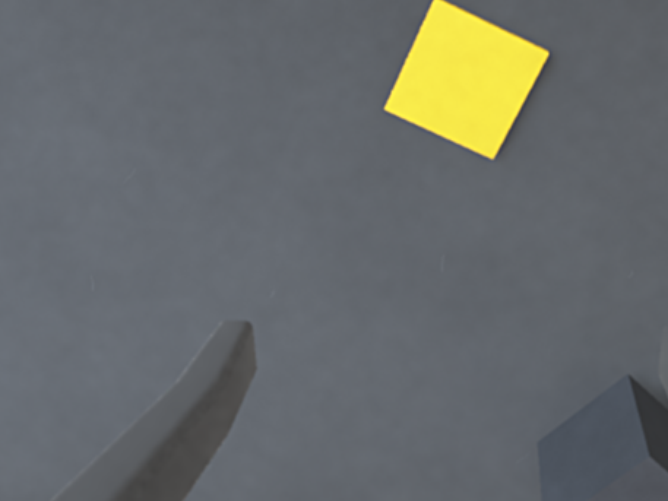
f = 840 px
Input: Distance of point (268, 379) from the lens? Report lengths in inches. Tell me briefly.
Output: The depth at point (268, 379) is 15.4 inches.
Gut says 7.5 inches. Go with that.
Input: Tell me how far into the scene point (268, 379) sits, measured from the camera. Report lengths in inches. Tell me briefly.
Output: Measured from the camera, point (268, 379) is 15.4 inches away.
